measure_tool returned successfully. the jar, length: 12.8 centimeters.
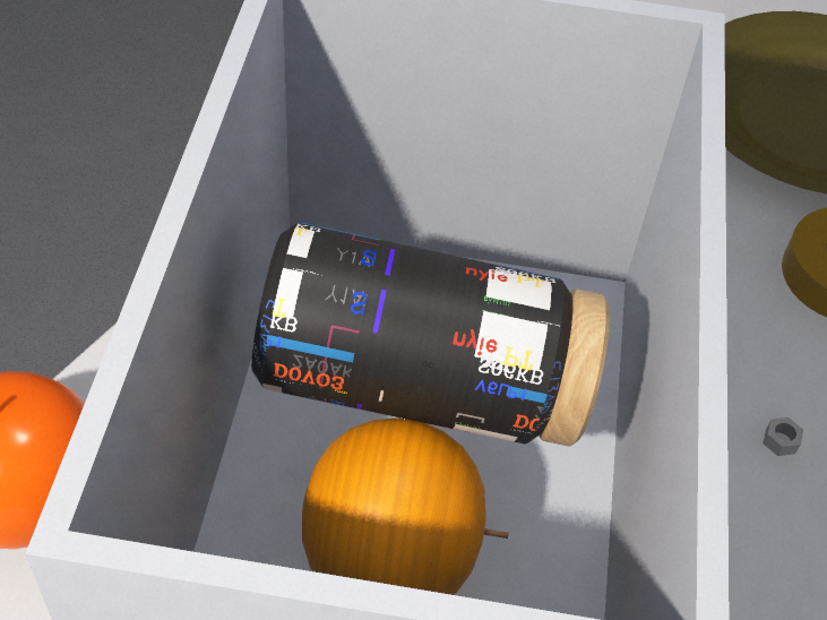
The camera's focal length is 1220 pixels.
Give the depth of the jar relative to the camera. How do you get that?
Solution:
Actual size ≈ 12.8 cm (from the question)
Edge pixels: (262, 301), (601, 374)
Apparent size = √((601 − 262)² + (374 − 301)²) = 347 px
Depth = focal length × actual size ÷ apparent size = 1220 × 12.8 ÷ 347 = 45.0 cm
